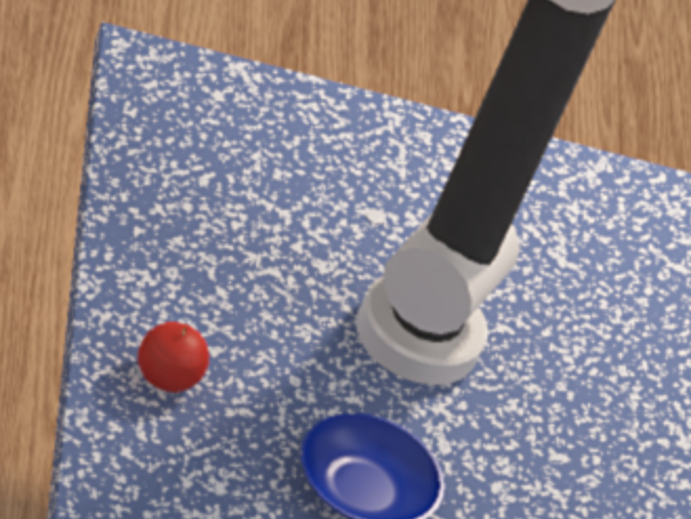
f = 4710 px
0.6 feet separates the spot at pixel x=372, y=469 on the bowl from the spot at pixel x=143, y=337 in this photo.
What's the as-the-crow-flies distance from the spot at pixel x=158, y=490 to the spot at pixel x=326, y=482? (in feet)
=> About 0.4 feet.
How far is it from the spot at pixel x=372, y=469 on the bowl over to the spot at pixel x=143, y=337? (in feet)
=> 0.6 feet.
